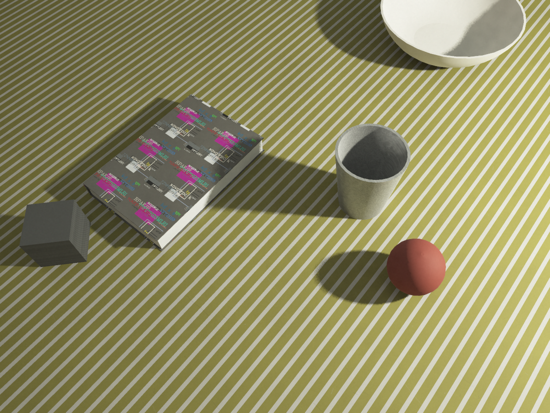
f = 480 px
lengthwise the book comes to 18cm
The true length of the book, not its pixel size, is 18cm.
